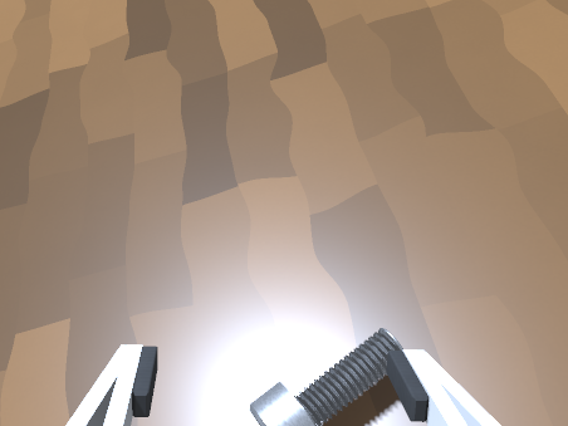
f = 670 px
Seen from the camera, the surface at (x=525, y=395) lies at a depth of 13.4 cm.
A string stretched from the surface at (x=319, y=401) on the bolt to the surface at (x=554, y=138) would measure 9 cm.
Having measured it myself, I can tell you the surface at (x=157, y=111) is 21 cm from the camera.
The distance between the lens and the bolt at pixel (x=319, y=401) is 12.8 cm.
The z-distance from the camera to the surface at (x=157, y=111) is 21 cm.
